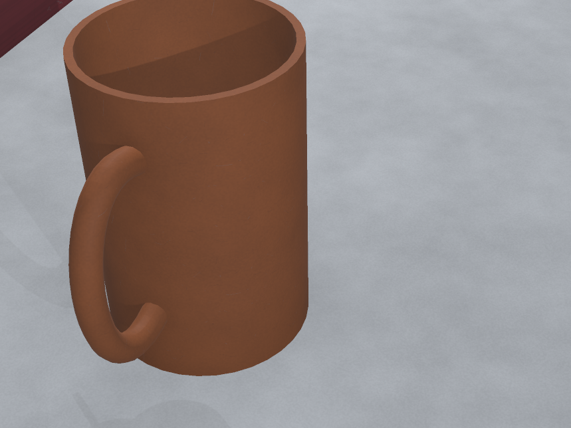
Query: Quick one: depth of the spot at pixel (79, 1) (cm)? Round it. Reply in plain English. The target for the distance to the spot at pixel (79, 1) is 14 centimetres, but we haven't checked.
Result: Close to 60 centimetres.
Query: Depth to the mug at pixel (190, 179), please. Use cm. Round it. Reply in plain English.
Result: Looks like 30 centimetres.
